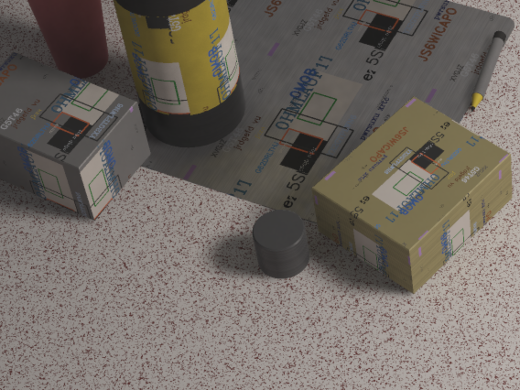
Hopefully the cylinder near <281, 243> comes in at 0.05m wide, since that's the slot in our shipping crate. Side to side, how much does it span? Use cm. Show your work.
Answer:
Depth ≈ 142.6 cm
Edges: (255, 248), (306, 239)
Apparent size = sqrt((306 - 255)^2 + (248 - 239)^2) = 52 px
Focal length ≈ 1840 px
Real size = depth * apparent size / focal length = 142.6 * 52 / 1840 = 4.0 cm
